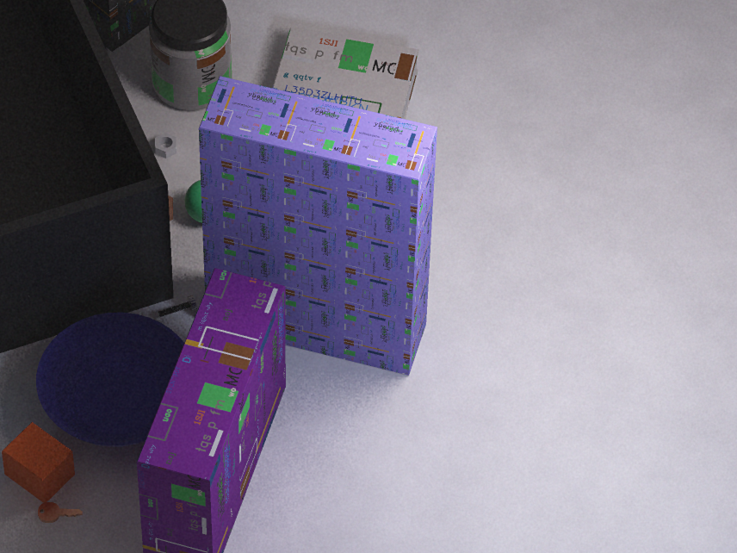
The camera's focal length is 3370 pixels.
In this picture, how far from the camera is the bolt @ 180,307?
About 2.99 meters.
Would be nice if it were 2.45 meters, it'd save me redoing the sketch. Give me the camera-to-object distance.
About 2.99 meters.
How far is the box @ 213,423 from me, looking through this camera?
About 2.75 meters.
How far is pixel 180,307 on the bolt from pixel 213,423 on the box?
About 0.26 meters.
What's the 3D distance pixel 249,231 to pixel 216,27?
About 0.28 meters.
